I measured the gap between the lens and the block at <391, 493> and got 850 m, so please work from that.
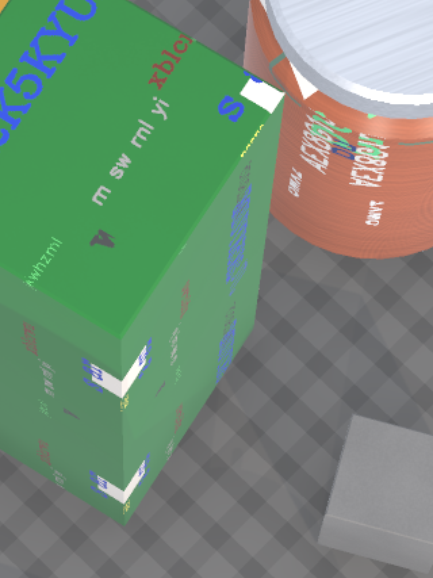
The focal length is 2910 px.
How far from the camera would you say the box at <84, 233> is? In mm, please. approximately 699 mm
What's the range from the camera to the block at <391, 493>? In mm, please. It looks closer to 850 mm, so I'd double-check that 850 m.
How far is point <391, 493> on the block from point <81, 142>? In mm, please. approximately 192 mm
